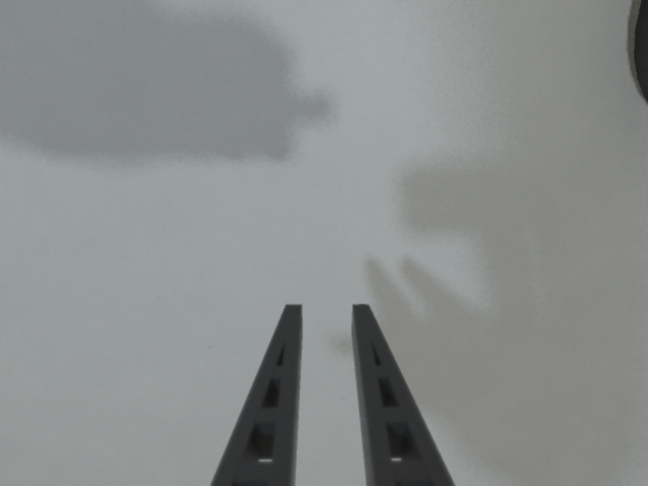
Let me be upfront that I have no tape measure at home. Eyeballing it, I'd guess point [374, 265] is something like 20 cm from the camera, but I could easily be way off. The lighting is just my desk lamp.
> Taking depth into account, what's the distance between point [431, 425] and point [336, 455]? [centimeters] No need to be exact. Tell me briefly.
Roughly 7 cm.
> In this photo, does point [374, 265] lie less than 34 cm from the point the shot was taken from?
yes
